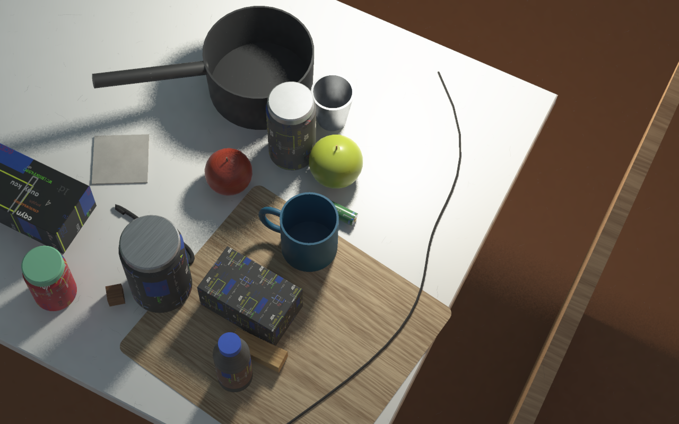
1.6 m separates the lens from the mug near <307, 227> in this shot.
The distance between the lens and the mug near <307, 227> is 1.6 m.
